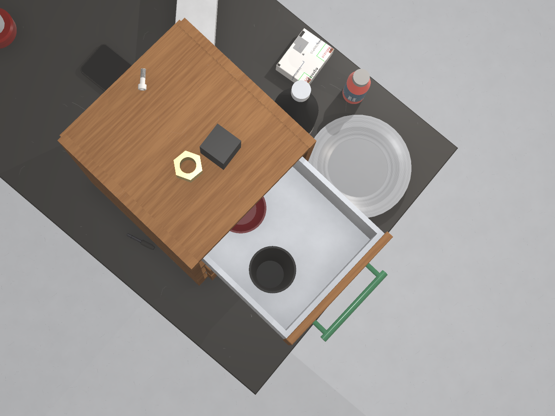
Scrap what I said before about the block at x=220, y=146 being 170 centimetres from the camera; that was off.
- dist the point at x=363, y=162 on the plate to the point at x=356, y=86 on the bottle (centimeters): 15
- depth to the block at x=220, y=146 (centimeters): 128
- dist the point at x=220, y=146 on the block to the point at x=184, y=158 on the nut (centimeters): 6
